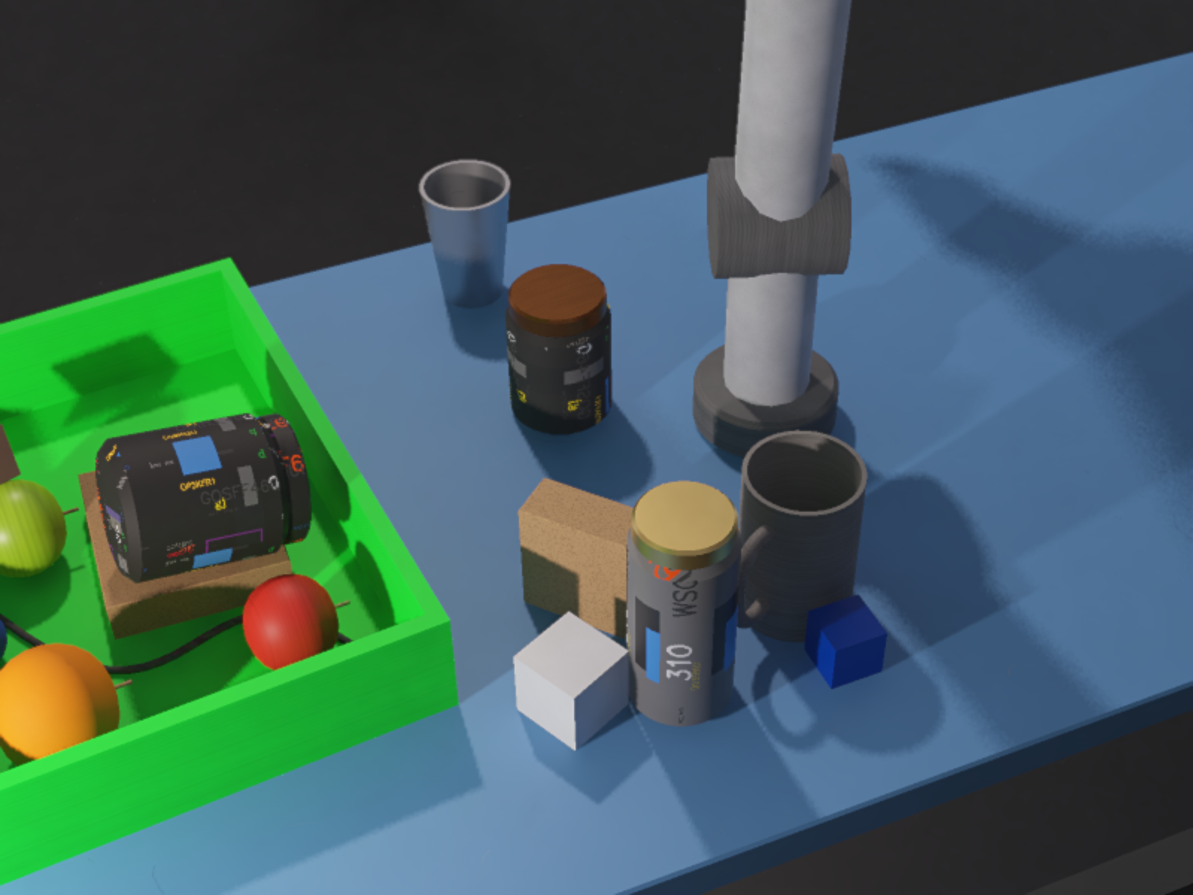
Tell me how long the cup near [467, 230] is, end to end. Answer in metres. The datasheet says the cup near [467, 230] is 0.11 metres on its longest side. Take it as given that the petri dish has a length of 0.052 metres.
The true length of the cup near [467, 230], not its pixel size, is 0.11 metres.
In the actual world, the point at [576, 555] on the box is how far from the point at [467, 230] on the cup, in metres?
Between the point at [576, 555] on the box and the point at [467, 230] on the cup, the distance is 0.324 metres.
